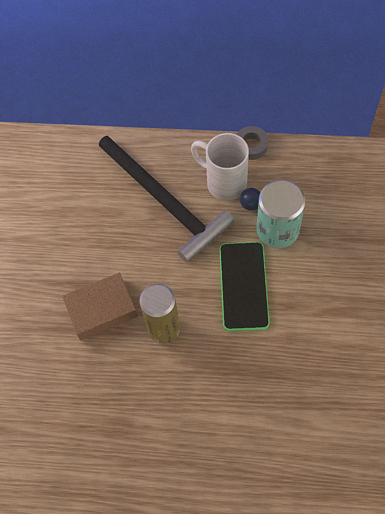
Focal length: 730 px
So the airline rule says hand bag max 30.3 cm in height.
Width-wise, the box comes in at 10.2 cm.
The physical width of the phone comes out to 7.4 cm.
